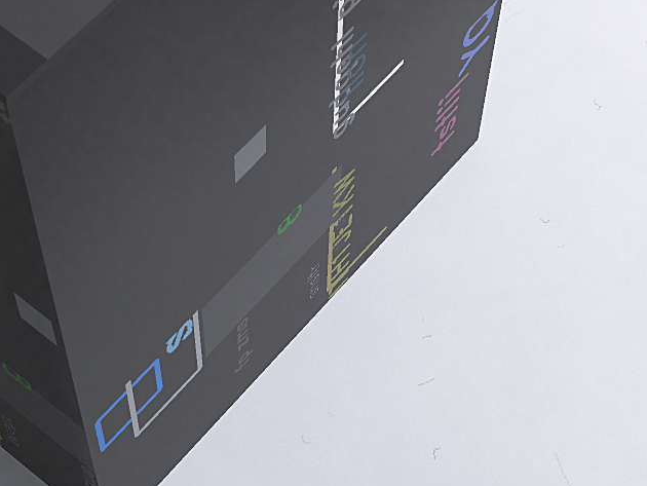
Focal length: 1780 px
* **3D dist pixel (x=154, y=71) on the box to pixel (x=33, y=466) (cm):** 17.3
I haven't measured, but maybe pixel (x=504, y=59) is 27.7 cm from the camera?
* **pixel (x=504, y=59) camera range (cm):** 54.1
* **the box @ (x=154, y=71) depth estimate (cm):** 32.5
